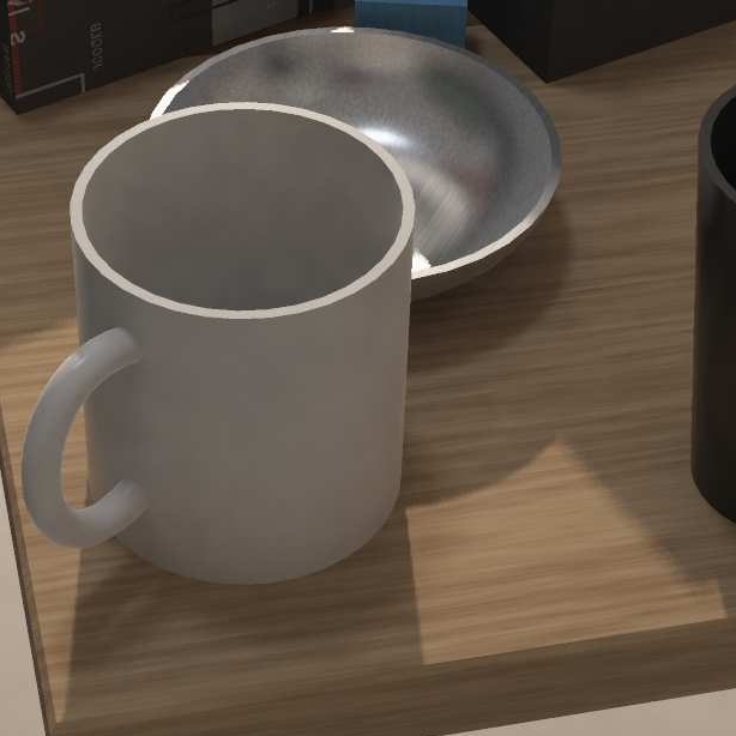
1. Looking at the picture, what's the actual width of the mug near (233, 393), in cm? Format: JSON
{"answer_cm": 8.7}
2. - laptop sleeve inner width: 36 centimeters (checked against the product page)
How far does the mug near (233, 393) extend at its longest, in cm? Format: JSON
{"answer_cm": 12.7}
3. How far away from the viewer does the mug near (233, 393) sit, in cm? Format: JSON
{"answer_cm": 60.9}
